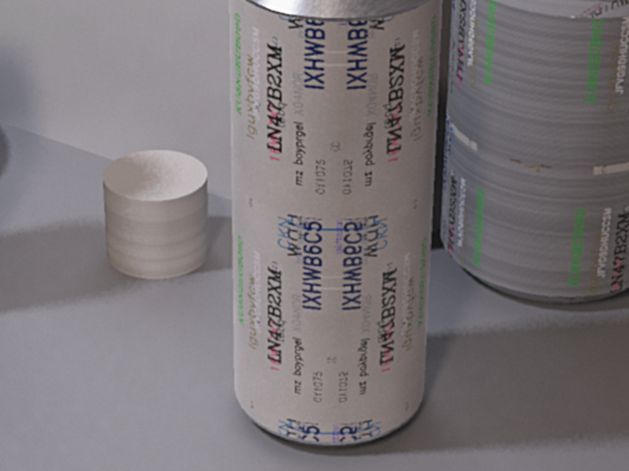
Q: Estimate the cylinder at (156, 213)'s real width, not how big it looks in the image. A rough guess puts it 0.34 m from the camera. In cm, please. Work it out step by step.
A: Depth ~ 60.5 cm
Edges: (104, 216), (207, 213)
Size in pixels = sqrt((207 - 104)**2 + (216 - 213)**2) = 103 px
Focal length ~ 1970 px
Physical size = depth * size in pixels / focal length = 60.5 * 103 / 1970 = 3.2 cm
